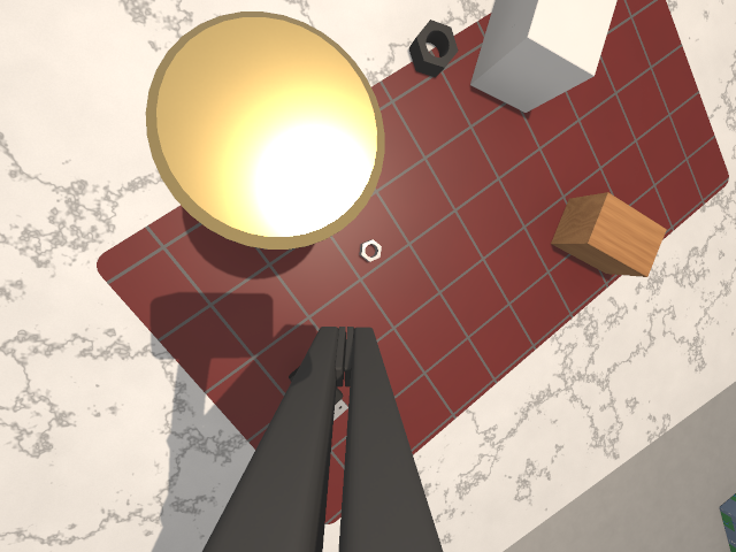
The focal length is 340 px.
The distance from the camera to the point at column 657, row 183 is 0.291 meters.
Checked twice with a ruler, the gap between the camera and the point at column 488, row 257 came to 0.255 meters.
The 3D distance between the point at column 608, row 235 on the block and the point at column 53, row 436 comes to 0.372 meters.
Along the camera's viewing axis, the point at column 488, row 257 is 0.255 meters out.
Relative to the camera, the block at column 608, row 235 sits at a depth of 0.24 meters.
